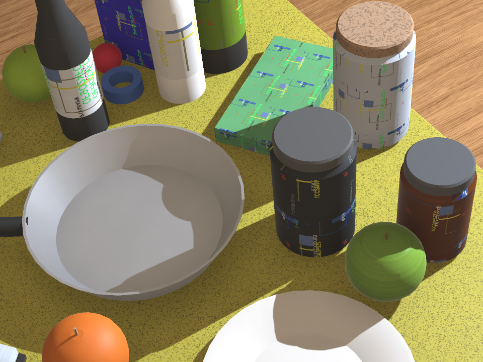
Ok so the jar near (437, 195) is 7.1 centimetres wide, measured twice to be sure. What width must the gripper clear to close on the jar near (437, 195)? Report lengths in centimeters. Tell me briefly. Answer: Using the given value, 7.1 centimetres.
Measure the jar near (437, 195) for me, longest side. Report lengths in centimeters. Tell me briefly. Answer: 12.1 centimetres.
